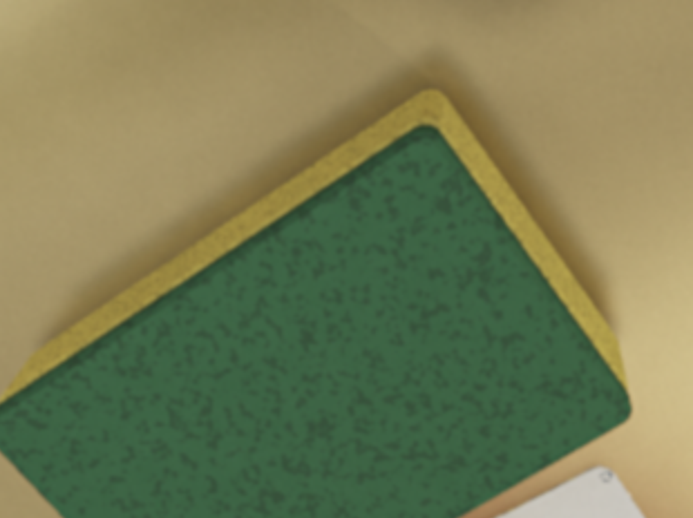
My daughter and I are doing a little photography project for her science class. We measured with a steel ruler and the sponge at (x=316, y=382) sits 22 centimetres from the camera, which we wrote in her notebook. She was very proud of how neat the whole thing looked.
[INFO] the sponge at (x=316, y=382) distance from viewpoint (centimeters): 22
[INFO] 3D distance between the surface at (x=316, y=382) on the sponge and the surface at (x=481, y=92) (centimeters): 5.8
